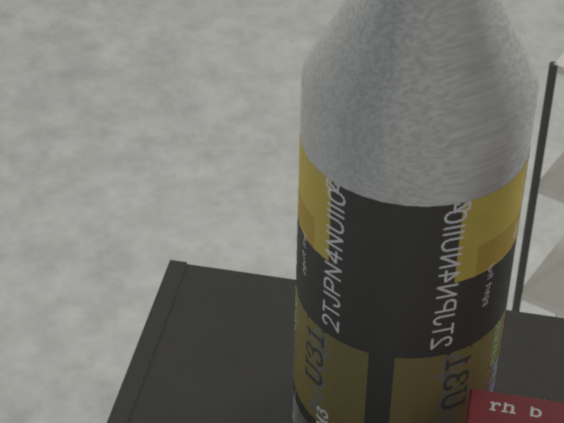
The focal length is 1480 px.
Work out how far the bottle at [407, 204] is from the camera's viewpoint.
Depth: 40.1 centimeters.
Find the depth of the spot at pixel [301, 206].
The camera is 43.4 centimeters from the spot at pixel [301, 206].
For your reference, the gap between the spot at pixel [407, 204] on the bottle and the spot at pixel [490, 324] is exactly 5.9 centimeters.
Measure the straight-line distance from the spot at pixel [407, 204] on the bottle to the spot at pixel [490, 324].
5.9 centimeters
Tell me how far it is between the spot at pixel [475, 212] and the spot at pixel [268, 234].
Straight line: 211.9 centimeters.
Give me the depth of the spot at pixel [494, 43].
It's 36.4 centimeters away.
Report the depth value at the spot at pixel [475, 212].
38 centimeters.
